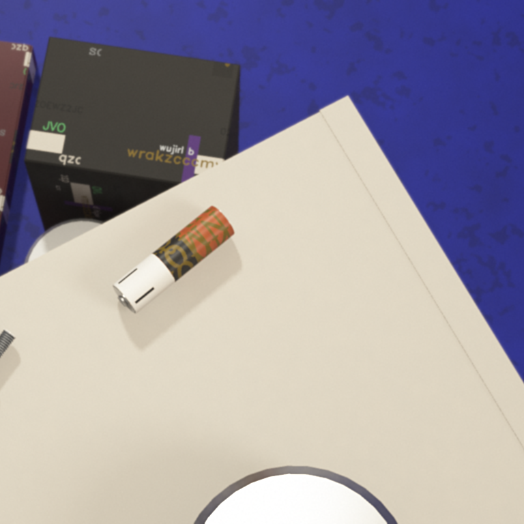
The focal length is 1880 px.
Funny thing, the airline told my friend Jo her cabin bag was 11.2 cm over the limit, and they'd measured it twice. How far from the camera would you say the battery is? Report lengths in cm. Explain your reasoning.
Actual size ≈ 1.4 cm
Edges: (161, 245), (184, 273)
Size in the image = √((184 − 161)² + (273 − 245)²) = 36 px
Depth = focal length × actual size / size in the image = 1880 × 1.4 / 36 = 73.1 cm
